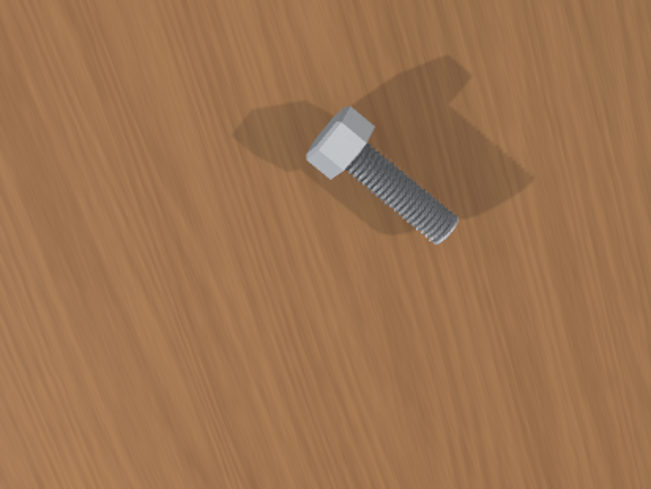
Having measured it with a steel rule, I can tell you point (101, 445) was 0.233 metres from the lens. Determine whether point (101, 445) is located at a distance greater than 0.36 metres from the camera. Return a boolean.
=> false
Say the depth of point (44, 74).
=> 0.21 metres
